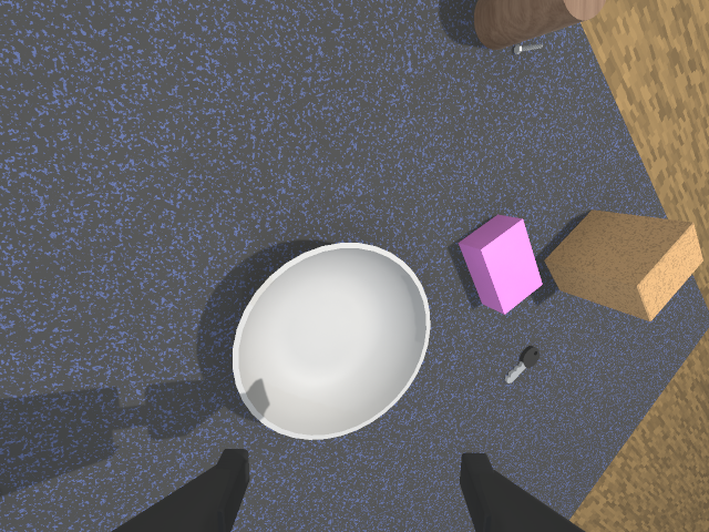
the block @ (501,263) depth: 27 centimeters
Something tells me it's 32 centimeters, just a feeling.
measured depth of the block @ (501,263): 27 centimeters
